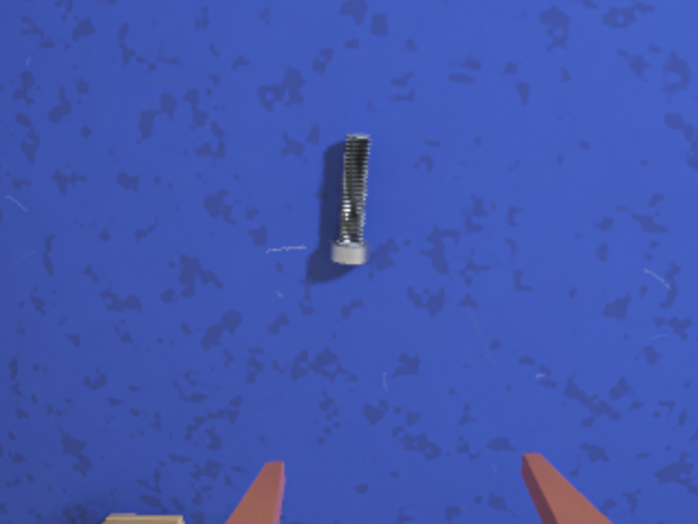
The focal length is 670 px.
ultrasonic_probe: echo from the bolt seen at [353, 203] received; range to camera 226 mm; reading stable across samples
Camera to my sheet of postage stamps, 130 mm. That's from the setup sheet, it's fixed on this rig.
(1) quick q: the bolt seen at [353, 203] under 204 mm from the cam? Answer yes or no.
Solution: No
